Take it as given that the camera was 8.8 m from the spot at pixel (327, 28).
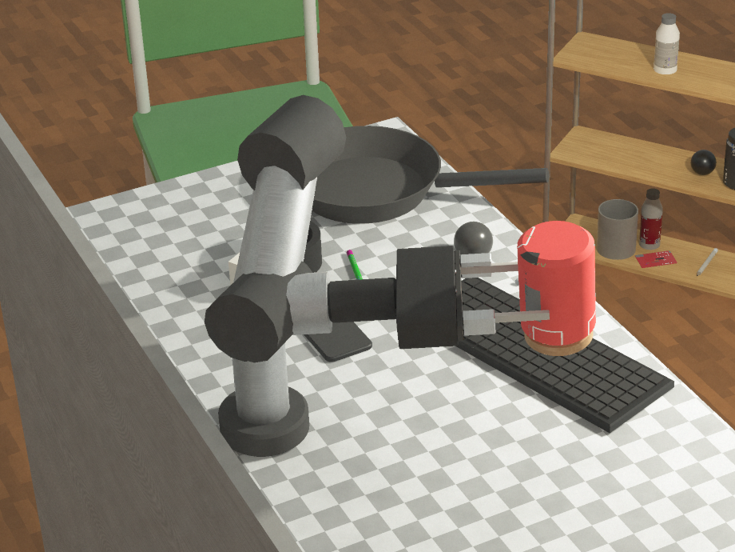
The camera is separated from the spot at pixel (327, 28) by 8.8 m.
